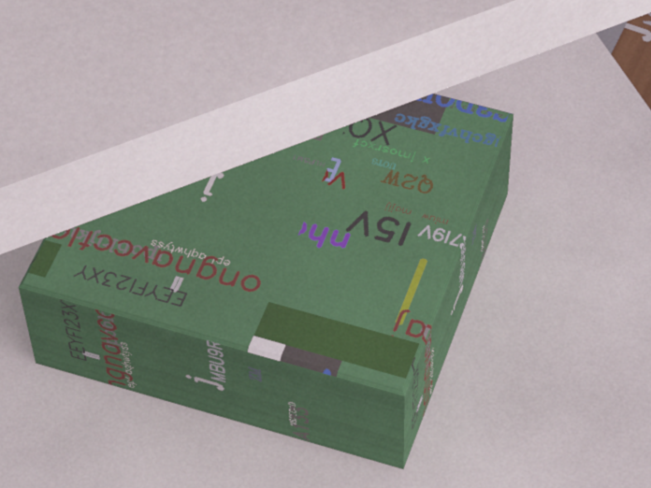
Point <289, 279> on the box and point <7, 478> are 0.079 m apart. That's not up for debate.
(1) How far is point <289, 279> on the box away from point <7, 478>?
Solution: 0.079 m
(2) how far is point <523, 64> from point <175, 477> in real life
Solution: About 0.149 m
